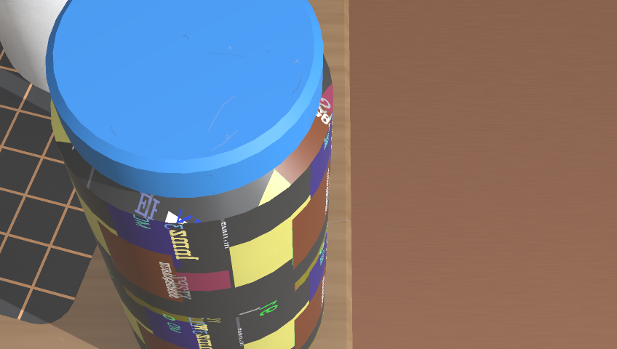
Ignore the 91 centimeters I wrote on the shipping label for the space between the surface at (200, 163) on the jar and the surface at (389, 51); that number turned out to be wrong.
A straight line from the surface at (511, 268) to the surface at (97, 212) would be 99 centimeters long.
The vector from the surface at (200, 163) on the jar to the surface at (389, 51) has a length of 113 centimeters.
